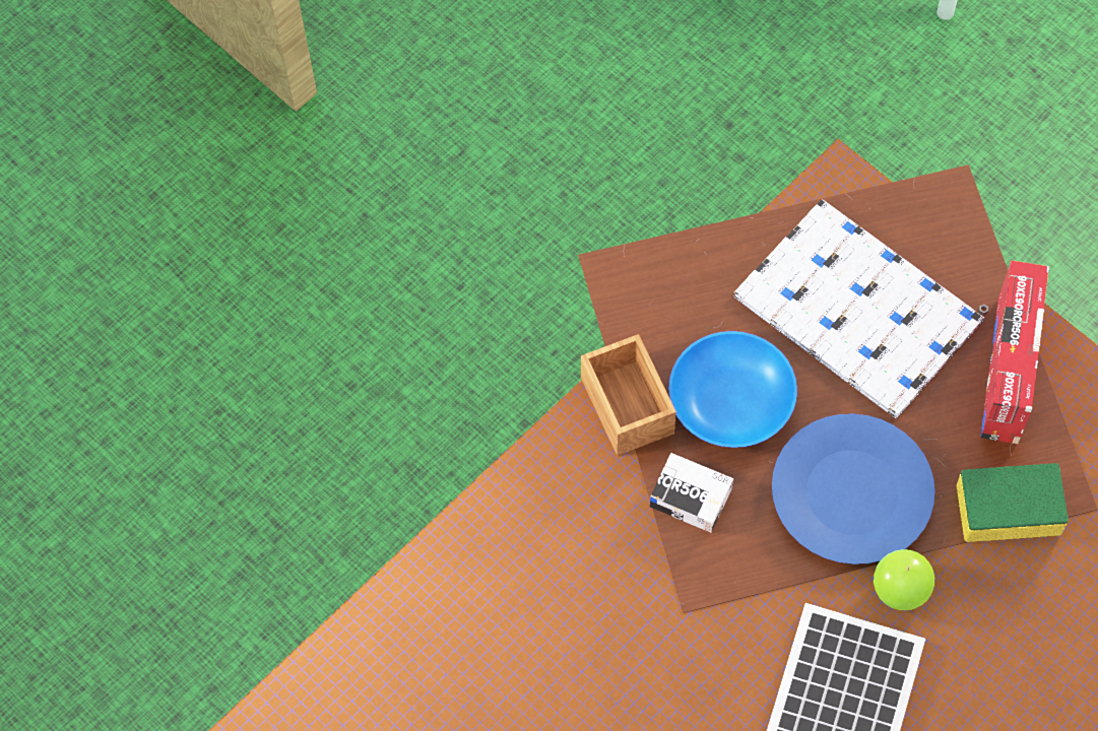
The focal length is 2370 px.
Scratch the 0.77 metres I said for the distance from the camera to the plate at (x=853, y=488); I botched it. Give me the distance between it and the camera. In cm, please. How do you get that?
Physical size ~ 17.3 cm
Endpoints: (772, 488), (933, 488)
Size in pixels = 933 - 772 = 161 px
Depth = focal length * physical size / size in pixels = 2370 * 17.3 / 161 = 254.7 cm
